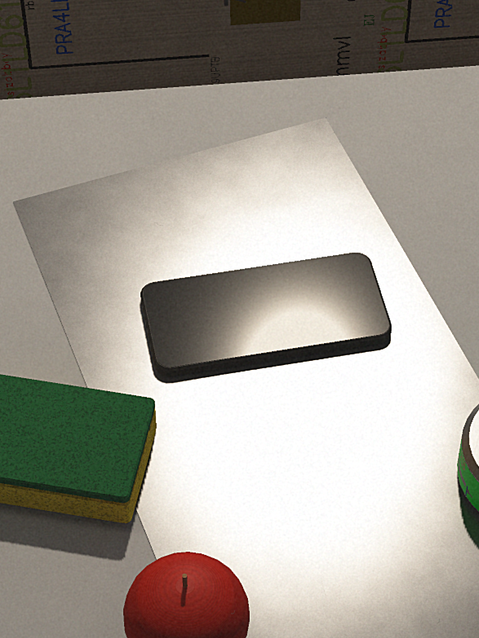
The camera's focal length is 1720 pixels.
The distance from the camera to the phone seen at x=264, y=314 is 42.4 in.
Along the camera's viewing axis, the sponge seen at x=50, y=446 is 39 in out.
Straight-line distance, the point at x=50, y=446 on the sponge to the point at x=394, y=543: 8.1 in.
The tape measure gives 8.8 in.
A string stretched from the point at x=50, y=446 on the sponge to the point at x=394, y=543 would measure 8.8 in.
